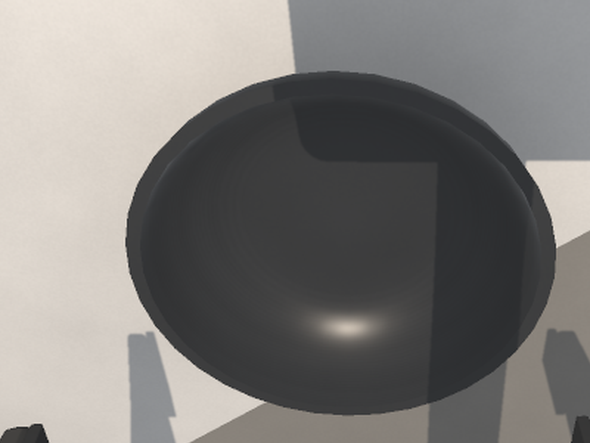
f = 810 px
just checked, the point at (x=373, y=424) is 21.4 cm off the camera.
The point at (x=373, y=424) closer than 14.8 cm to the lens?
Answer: no
